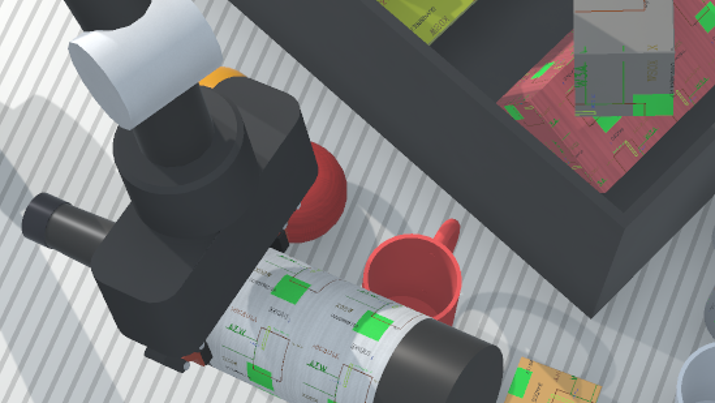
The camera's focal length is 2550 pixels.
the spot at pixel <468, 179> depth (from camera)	1.81 metres
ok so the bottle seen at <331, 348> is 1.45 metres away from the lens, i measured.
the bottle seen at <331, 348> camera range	1.45 metres
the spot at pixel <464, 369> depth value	1.43 metres
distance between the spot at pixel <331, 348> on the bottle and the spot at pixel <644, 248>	0.47 metres
